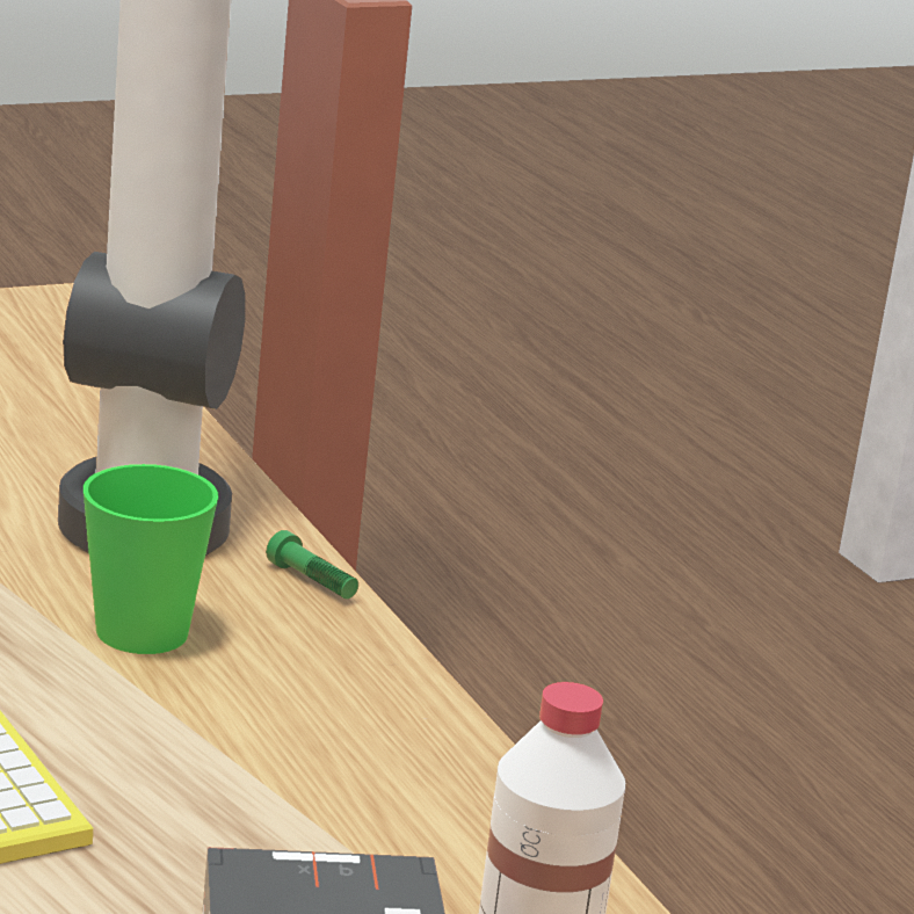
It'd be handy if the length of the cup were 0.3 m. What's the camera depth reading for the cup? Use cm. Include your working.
Real span ~ 12.3 cm
Opposite edges: (150, 464), (150, 653)
Span in the image = 653 - 464 = 189 px
Focal length ~ 2470 px
Depth = focal length * real span / span in the image = 2470 * 12.3 / 189 = 160.7 cm
